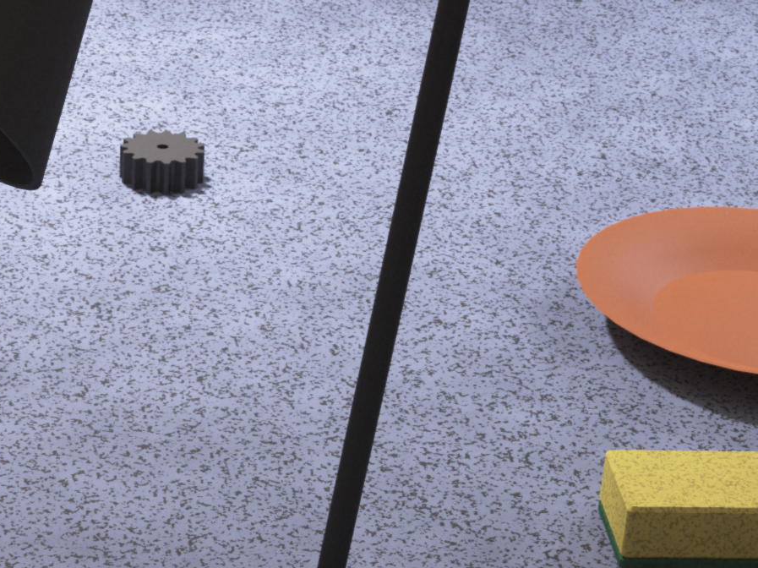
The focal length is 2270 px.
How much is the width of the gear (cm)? 5 centimetres
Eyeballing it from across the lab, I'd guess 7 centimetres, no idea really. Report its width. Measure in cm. 5 centimetres
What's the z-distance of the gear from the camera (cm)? 142 centimetres
